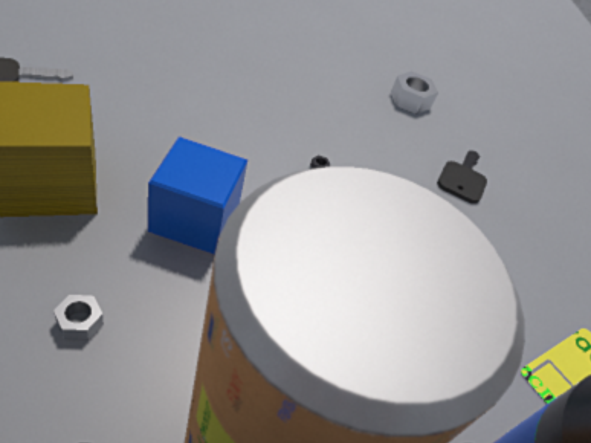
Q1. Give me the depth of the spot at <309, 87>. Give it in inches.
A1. 14.4in

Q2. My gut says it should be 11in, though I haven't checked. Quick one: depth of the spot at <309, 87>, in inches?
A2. 14.4in

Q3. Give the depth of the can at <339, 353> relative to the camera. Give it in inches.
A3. 3.7in

